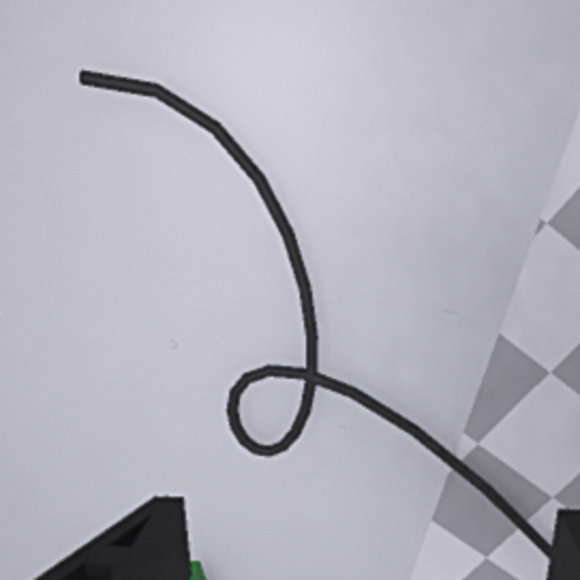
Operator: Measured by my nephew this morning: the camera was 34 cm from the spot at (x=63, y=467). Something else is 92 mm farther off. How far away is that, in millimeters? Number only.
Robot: 432
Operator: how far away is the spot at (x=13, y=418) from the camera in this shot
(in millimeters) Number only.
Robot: 334
